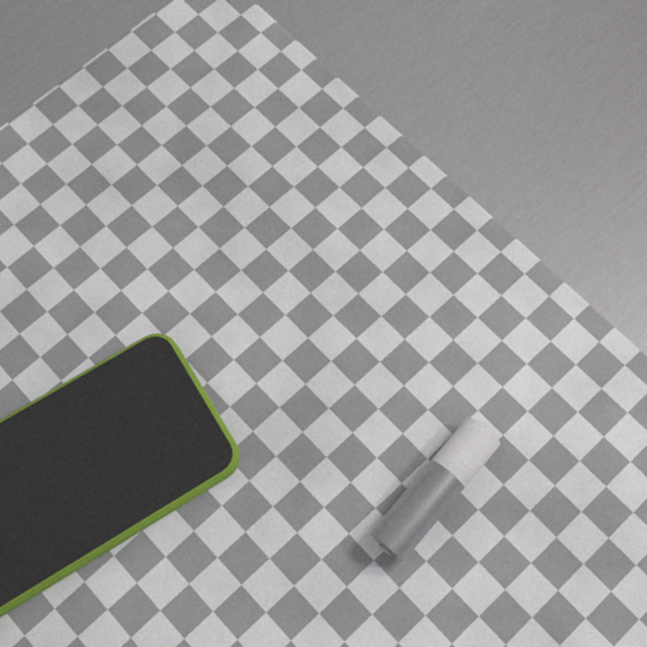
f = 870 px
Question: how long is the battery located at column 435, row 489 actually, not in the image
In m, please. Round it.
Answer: Looks like 0.07 m.

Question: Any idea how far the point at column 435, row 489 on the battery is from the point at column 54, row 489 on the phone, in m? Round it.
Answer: It comes to 0.16 m.

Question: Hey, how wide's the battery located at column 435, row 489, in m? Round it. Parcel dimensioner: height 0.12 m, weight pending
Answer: I'd say 0.02 m.

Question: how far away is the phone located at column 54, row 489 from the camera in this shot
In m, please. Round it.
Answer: Roughly 0.37 m from the viewpoint.

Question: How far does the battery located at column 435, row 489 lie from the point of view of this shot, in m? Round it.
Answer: That's 0.36 m.

